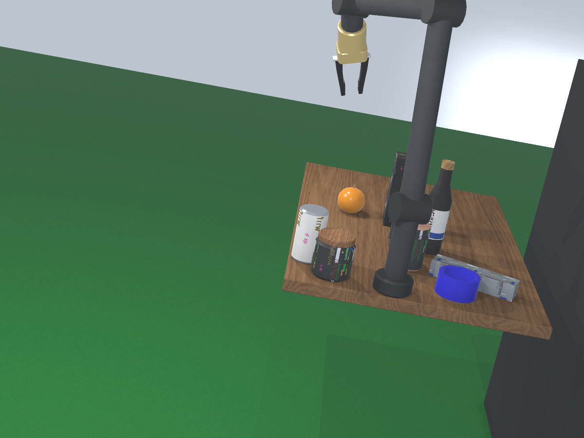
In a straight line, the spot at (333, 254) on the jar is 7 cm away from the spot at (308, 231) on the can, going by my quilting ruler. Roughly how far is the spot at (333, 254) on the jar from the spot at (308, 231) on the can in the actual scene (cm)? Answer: 7 cm
